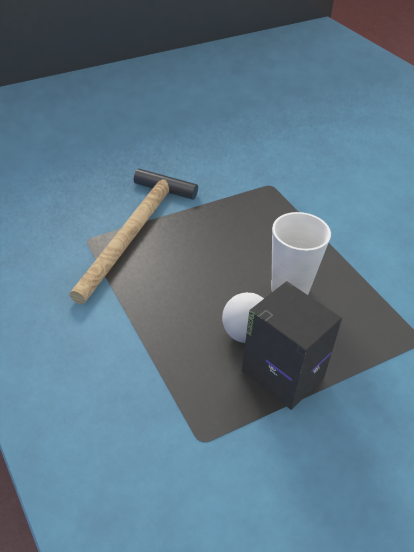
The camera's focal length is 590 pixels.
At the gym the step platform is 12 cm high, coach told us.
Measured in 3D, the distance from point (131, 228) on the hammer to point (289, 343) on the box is 37 cm.
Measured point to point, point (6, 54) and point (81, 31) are 17 cm apart.
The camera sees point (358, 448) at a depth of 69 cm.
